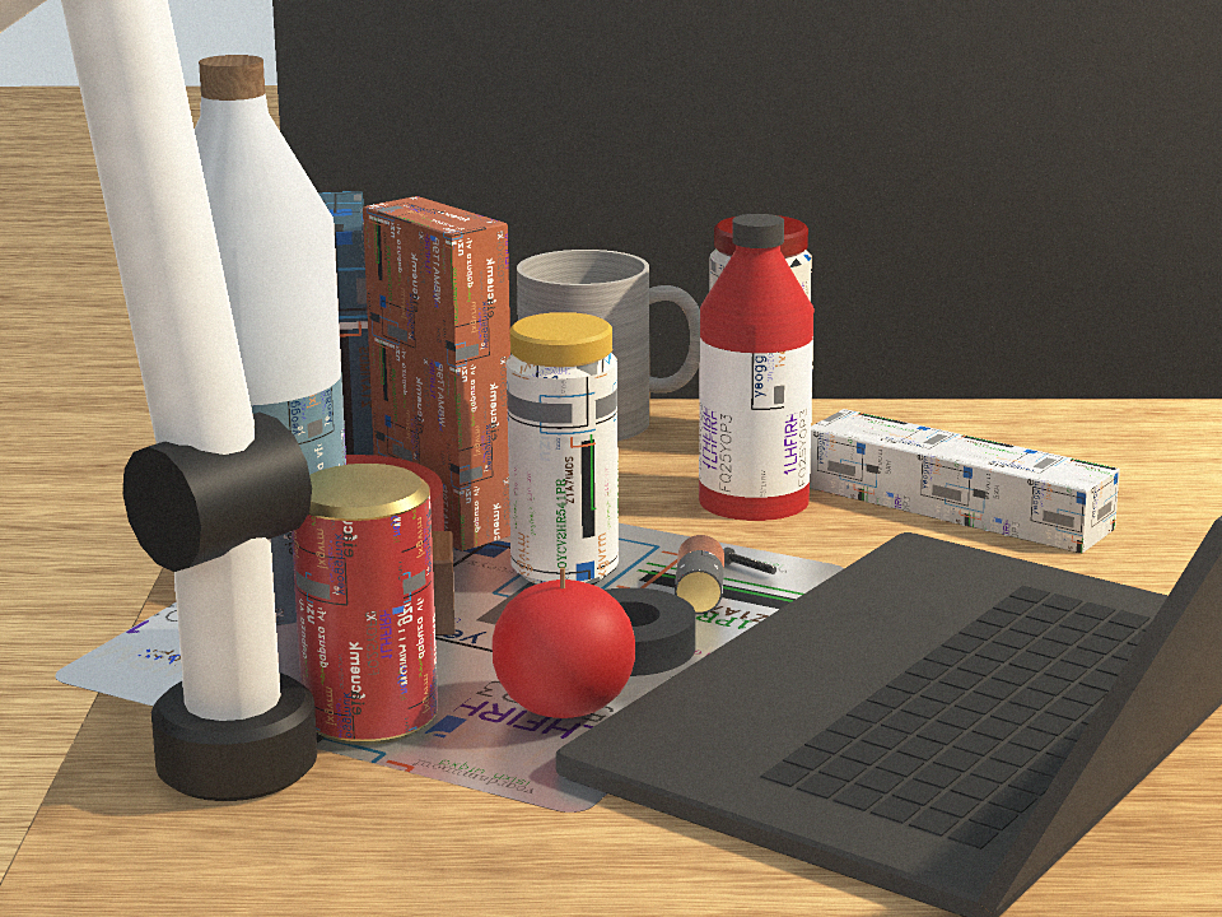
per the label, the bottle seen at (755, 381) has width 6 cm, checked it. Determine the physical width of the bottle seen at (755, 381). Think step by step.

True span ~ 6.0 cm (as stated)
No estimate is needed, so the answer is 6.0 cm.
